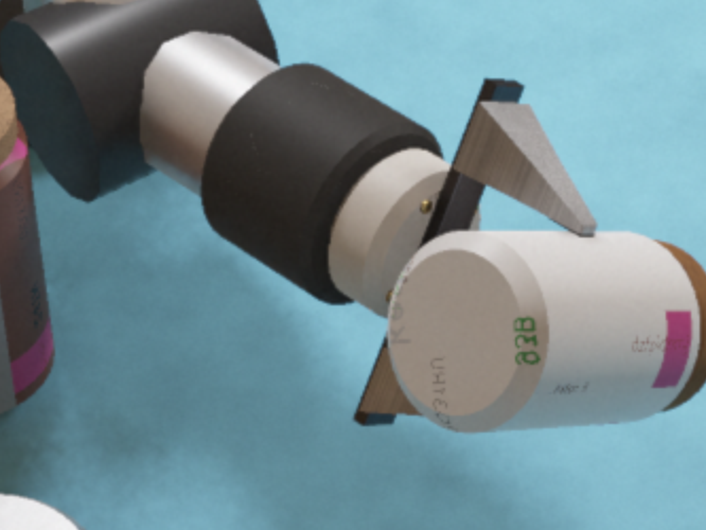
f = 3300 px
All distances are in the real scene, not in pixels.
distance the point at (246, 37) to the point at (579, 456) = 20 cm
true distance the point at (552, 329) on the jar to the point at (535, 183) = 7 cm
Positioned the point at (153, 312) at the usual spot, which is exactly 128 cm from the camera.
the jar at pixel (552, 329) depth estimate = 105 cm
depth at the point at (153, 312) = 128 cm
